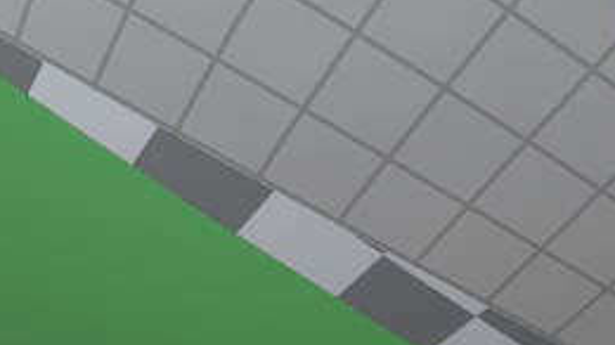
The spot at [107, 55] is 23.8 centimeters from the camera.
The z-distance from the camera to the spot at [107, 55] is 23.8 centimeters.
